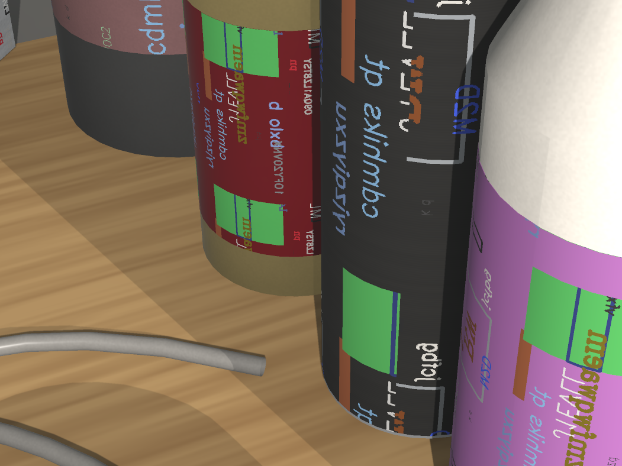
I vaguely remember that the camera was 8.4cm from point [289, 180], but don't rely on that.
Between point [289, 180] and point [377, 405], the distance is 6.8cm.
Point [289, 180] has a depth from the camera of 32.8cm.
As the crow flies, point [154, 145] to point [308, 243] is 9.2cm.
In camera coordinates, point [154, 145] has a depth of 41cm.
